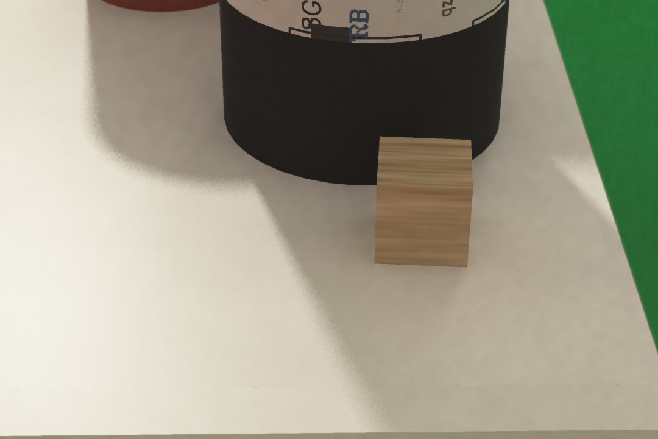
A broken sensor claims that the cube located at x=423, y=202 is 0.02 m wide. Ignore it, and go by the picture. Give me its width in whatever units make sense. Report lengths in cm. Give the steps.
Depth ~ 31.8 cm
Edges: (376, 199), (471, 203)
Apparent size = sqrt((471 - 376)**2 + (203 - 199)**2) = 95 px
Focal length ~ 1400 px
True size = depth * apparent size / focal length = 31.8 * 95 / 1400 = 2.2 cm
